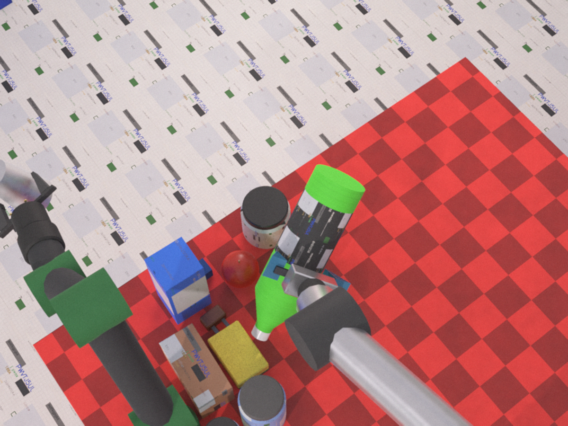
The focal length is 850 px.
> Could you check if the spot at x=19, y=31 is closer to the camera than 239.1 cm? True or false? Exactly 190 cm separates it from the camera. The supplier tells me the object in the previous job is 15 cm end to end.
true
